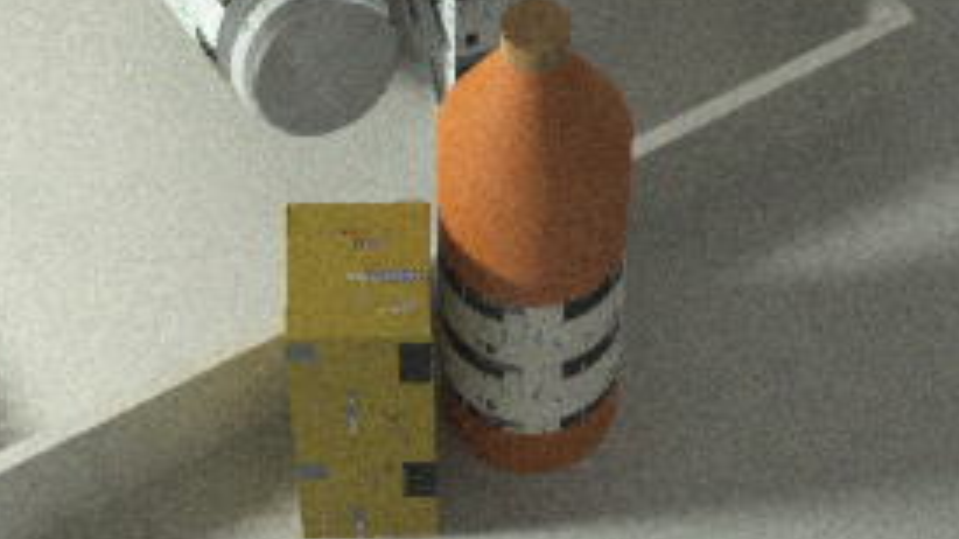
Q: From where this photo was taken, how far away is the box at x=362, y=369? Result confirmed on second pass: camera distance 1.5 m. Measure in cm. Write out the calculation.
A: Depth ≈ 150.0 cm (given)
So the depth is 150.0 cm.
